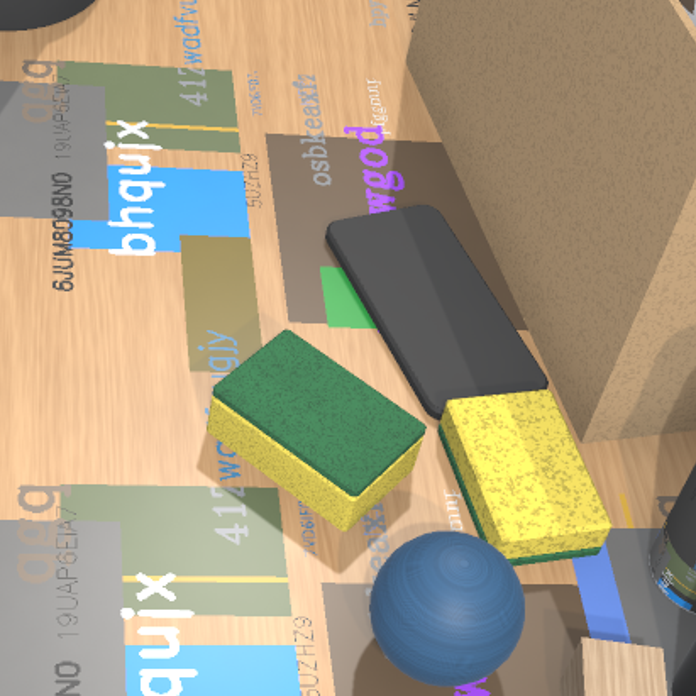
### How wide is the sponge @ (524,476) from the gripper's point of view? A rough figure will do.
Roughly 6cm.

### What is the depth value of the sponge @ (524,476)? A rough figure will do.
80cm from the camera.

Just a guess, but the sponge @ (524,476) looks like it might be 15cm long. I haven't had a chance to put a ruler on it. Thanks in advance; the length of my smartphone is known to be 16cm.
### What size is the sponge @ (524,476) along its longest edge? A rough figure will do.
It's about 9cm long.

